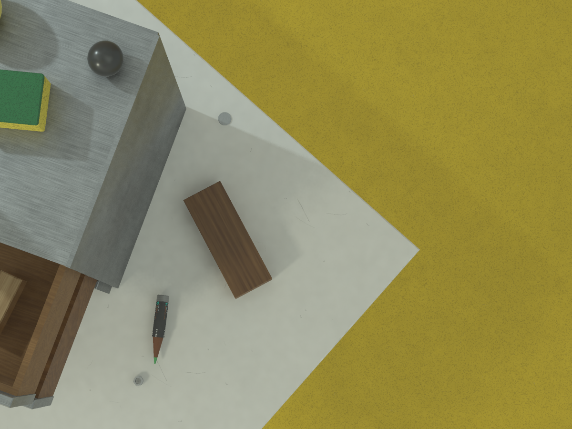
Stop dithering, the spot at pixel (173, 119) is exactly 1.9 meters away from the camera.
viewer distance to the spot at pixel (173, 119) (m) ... 1.9
